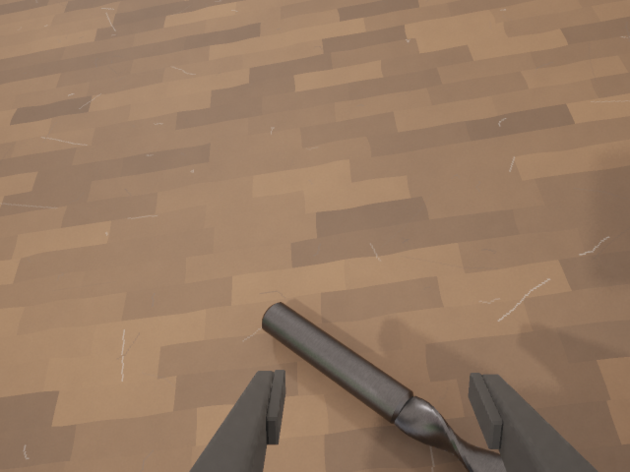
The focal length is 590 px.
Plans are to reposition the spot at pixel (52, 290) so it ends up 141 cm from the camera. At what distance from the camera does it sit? 23.9 cm
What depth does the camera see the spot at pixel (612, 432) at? 17.1 cm
